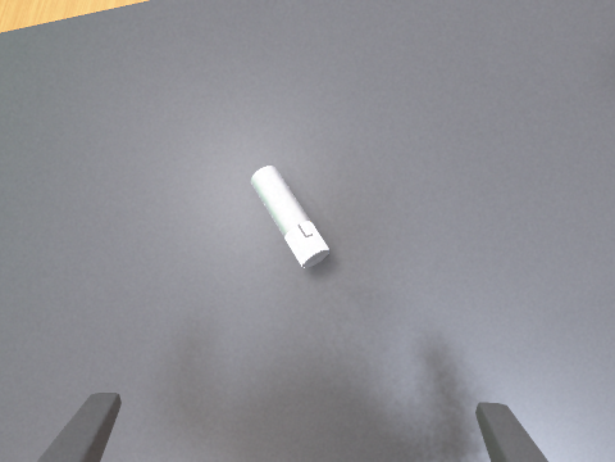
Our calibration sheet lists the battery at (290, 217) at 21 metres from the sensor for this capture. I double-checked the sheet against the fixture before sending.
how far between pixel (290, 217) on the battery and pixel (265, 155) 0.045 metres
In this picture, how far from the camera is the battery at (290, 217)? It looks closer to 0.206 metres, so I'd double-check that 21 metres.
